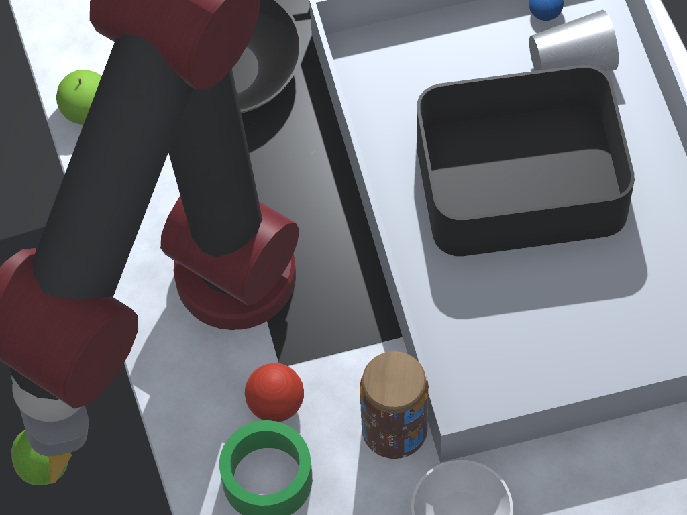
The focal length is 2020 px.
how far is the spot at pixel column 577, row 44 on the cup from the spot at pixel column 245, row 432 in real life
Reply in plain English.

Close to 63 cm.

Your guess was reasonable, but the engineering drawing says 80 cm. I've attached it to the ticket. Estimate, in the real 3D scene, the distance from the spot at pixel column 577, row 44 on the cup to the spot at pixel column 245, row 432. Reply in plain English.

80 cm

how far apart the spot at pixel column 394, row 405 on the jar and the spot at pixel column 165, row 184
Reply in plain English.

I get 60 cm.

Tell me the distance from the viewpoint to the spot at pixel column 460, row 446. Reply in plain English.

The camera is 284 cm from the spot at pixel column 460, row 446.

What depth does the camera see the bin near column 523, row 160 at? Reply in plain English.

309 cm.

